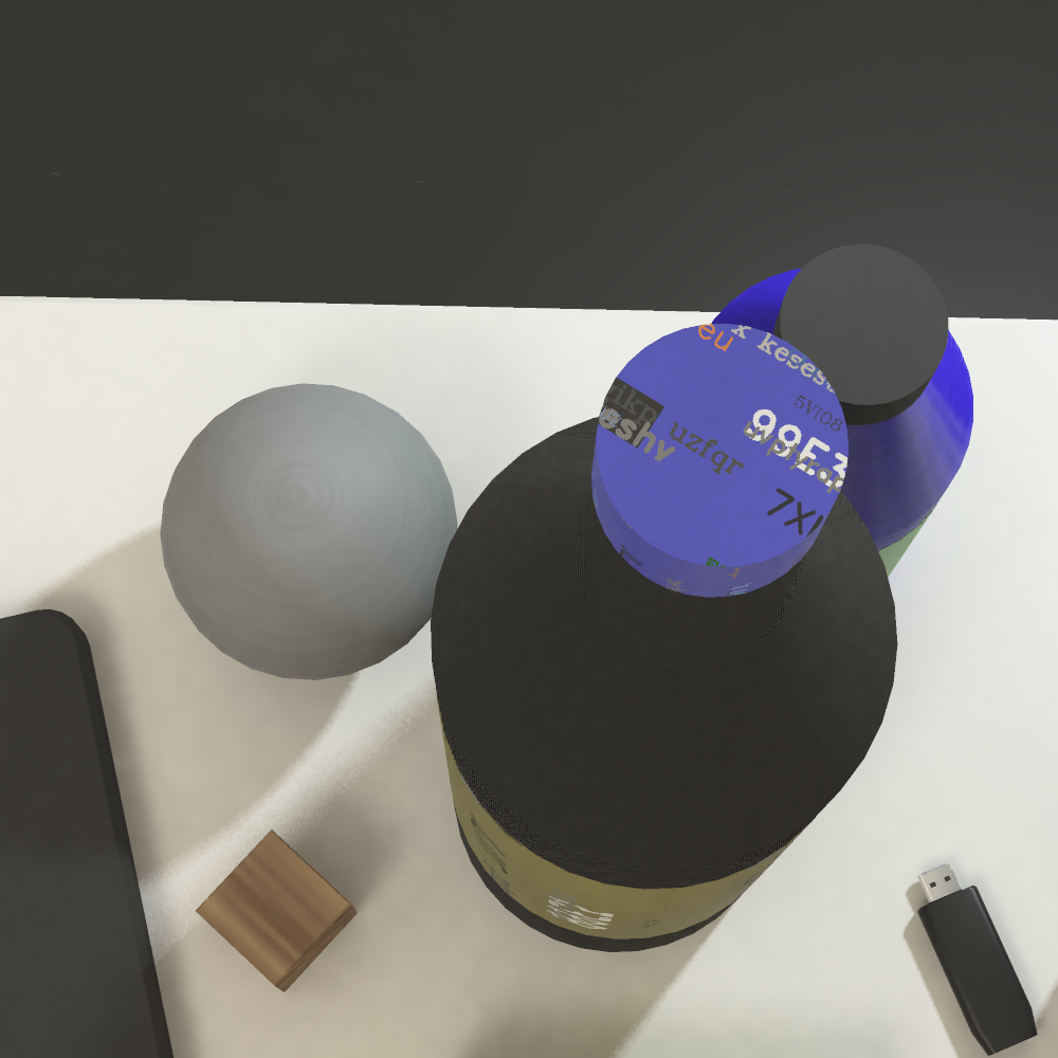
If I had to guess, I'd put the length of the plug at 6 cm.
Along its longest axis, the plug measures 4 cm.
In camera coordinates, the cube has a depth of 56 cm.
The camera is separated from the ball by 54 cm.
